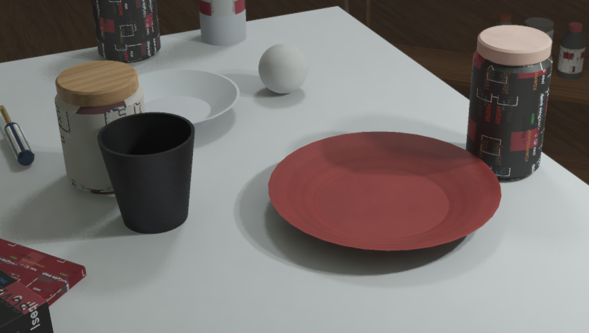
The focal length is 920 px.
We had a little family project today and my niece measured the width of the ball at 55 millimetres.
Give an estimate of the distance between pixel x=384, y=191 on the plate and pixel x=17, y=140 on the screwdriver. 379 millimetres.
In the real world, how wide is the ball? 55 millimetres.
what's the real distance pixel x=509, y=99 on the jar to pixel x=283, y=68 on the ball 288 millimetres.
